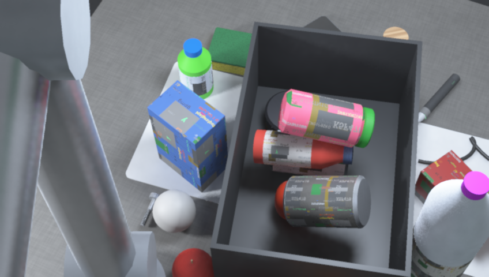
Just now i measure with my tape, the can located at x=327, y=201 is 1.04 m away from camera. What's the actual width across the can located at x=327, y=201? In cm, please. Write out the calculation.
Depth ≈ 104.0 cm, as given
Edge pixels: (326, 176), (326, 227)
Span in the image = 227 - 176 = 51 px
Focal length ≈ 740 px
Physical span = depth · span in the image / focal length = 104.0 · 51 / 740 = 7.2 cm
